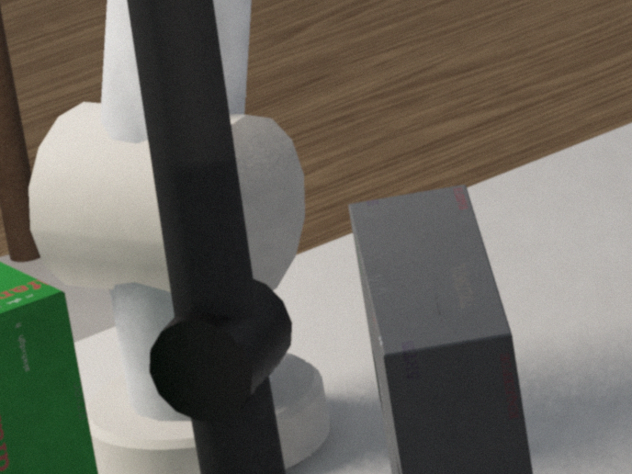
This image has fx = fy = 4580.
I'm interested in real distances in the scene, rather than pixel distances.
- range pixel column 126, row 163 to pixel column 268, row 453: 0.2 m
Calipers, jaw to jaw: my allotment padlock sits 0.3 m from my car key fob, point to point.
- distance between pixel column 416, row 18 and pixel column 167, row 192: 3.1 m
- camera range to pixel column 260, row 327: 2.4 m
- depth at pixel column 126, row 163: 2.5 m
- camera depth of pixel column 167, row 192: 2.3 m
